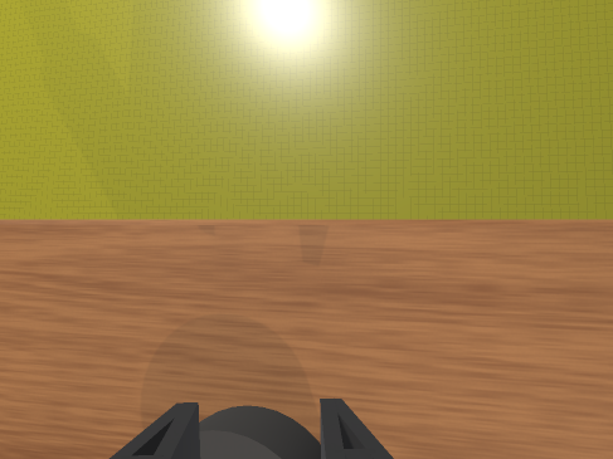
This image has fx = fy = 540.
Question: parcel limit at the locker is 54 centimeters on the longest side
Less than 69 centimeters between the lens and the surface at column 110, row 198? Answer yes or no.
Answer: no

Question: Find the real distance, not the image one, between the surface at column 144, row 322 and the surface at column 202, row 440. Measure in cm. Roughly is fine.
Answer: 5 centimeters

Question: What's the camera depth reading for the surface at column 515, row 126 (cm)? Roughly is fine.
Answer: 79 centimeters

